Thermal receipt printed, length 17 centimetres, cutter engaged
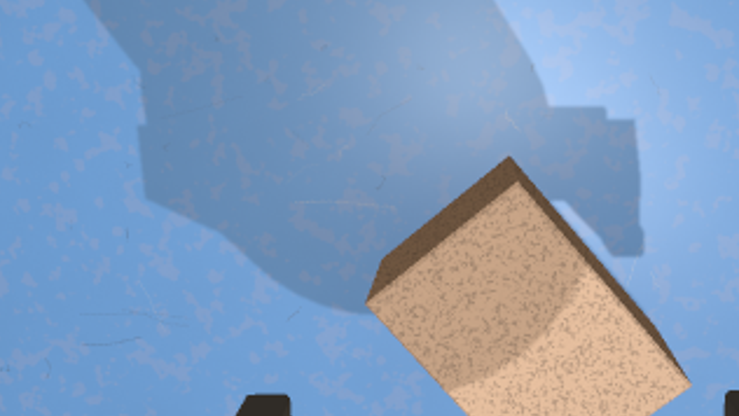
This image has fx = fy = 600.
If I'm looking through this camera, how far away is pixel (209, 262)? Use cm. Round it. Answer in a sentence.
Along the camera's viewing axis, pixel (209, 262) is 18 centimetres out.
